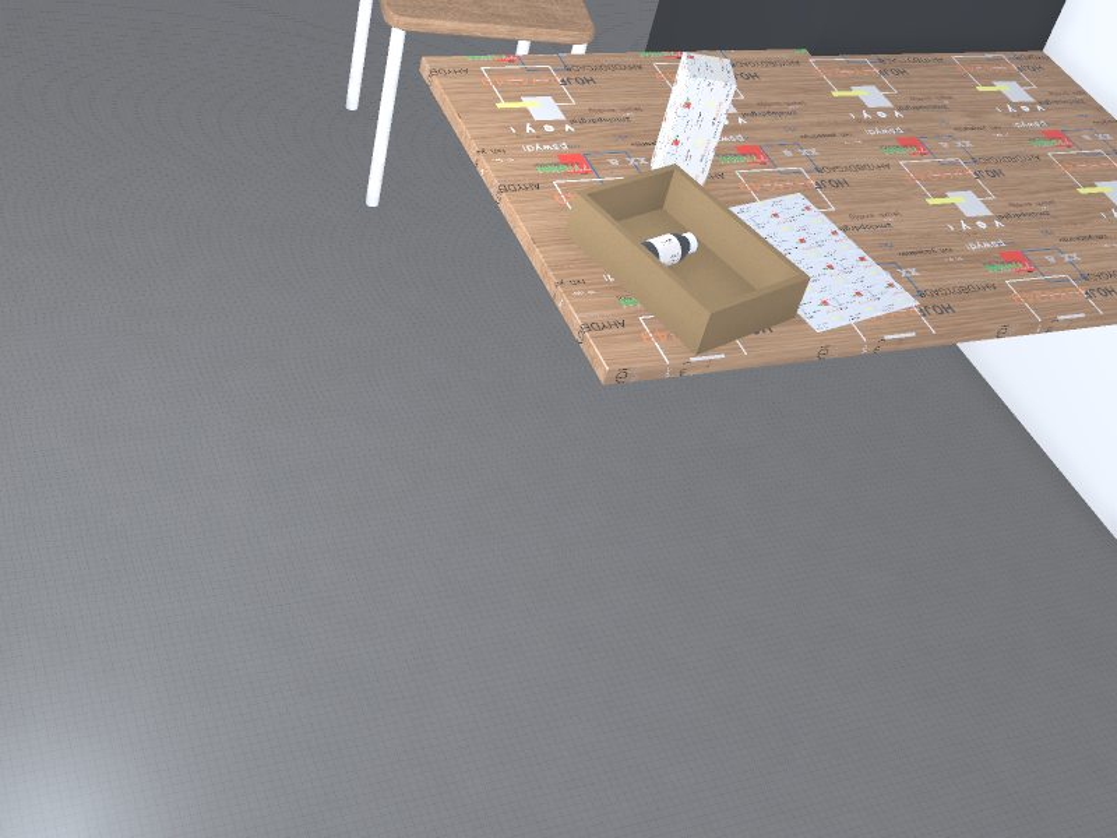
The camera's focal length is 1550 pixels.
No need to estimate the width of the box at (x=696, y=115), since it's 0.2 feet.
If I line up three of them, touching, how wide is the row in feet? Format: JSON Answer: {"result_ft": 0.6}
